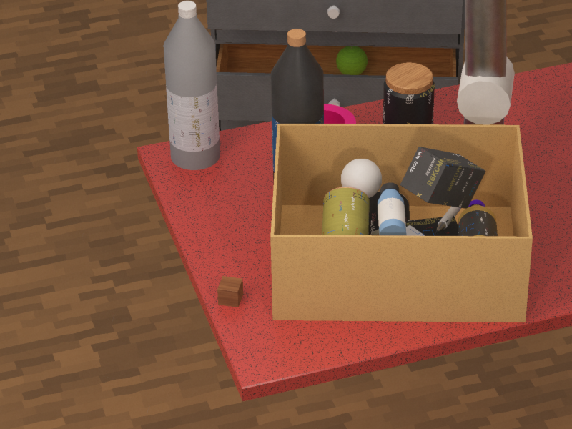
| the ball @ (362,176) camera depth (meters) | 3 |
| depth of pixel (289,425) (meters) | 4 |
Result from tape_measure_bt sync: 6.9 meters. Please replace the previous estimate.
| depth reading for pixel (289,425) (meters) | 6.9 |
